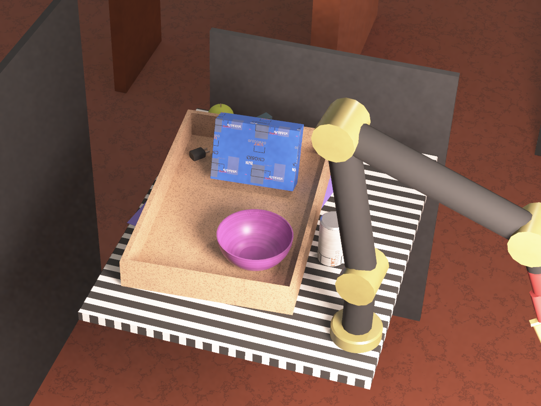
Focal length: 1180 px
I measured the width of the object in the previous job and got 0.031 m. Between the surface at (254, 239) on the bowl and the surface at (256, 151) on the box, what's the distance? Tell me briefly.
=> The distance is about 0.24 m.
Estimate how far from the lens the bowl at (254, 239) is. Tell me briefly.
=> It's roughly 2.81 m from the lens.
